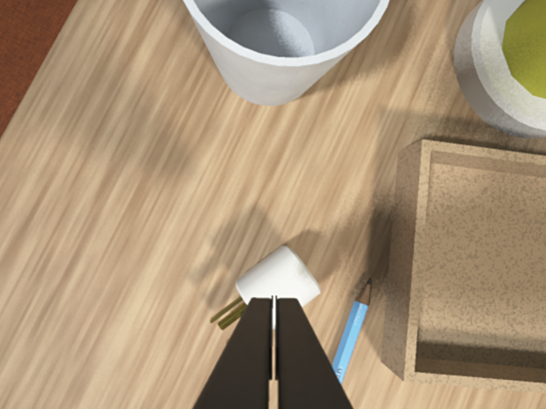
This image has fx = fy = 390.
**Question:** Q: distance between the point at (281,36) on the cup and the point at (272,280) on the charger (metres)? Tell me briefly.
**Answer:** ~0.132 meters

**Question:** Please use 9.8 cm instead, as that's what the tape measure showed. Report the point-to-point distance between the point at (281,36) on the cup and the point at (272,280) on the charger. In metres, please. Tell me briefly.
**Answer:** I get 0.098 meters.

